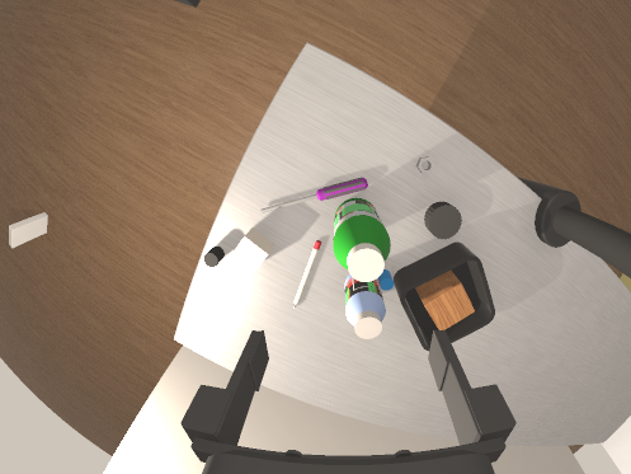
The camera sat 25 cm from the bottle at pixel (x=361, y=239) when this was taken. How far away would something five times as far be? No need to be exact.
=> 125 cm
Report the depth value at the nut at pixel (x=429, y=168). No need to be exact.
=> approximately 34 cm
